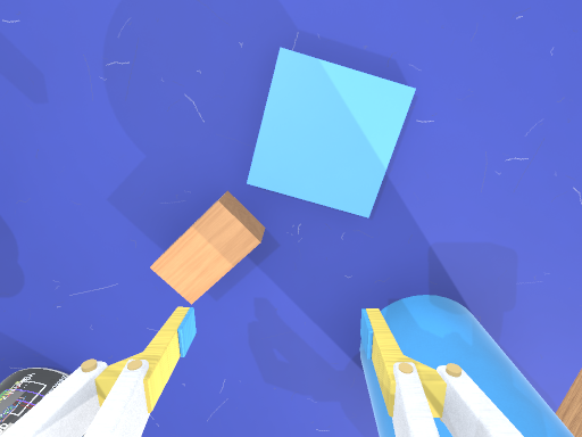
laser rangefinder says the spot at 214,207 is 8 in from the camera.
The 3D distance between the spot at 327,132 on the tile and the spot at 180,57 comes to 3.8 in.
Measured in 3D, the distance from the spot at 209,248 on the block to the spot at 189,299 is 1.5 in.
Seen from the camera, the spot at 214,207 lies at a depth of 8 in.
